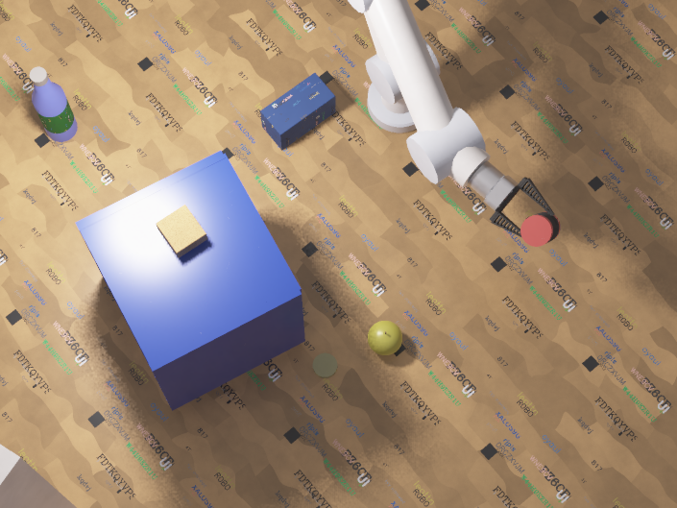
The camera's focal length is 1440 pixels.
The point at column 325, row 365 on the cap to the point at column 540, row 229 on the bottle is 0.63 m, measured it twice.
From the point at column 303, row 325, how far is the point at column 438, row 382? approximately 0.36 m
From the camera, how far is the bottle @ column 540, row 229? approximately 3.12 m
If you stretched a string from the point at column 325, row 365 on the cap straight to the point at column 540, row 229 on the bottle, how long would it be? 0.63 m
